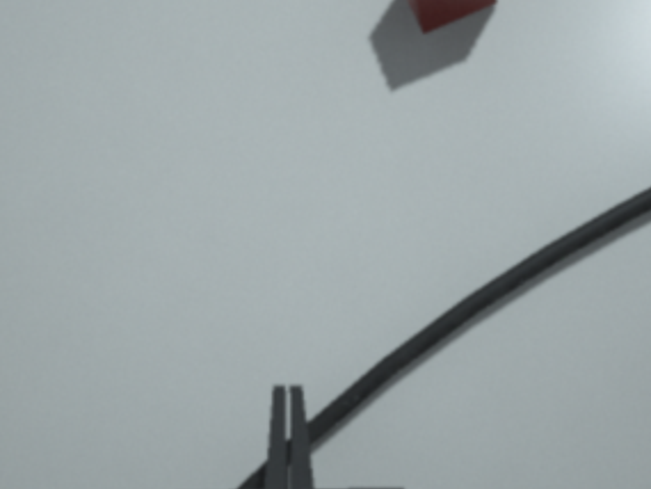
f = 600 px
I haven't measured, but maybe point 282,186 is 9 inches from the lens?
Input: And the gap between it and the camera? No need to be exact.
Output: About 7 inches
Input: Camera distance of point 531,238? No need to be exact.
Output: About 6 inches
